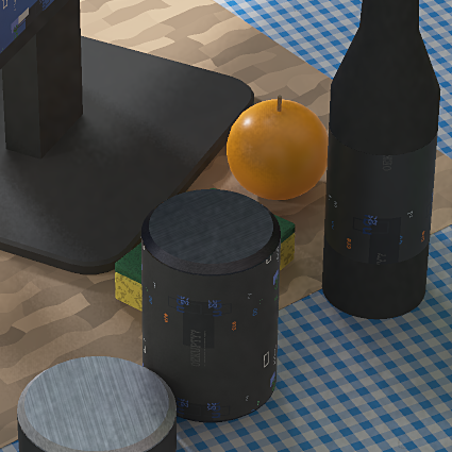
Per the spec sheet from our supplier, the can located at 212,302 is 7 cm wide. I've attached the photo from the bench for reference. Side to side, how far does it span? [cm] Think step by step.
True size ≈ 7.0 cm, as given
There's nothing to calculate: the width is 7.0 cm.
